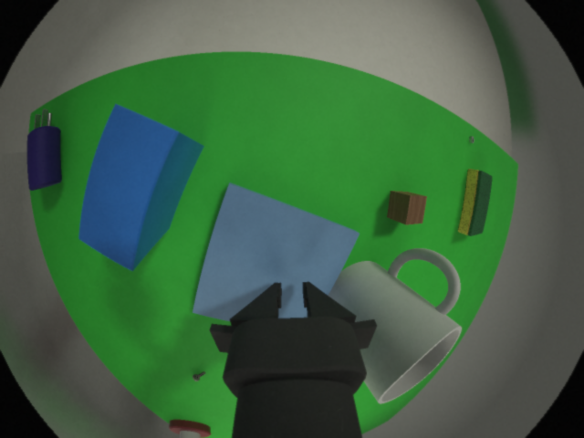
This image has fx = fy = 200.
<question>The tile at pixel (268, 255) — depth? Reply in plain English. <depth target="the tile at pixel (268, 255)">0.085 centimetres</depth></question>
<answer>0.085 centimetres can't be right. It looks like about 14.2 centimetres.</answer>
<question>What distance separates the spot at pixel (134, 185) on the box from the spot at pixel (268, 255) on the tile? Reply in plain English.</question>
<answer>Roughly 10.2 centimetres in a straight line.</answer>
